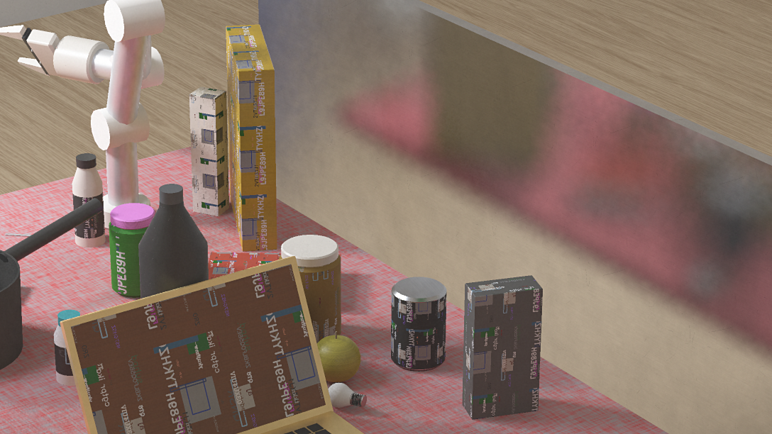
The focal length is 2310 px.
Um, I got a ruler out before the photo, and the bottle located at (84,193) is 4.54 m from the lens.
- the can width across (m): 0.1
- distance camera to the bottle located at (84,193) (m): 4.54
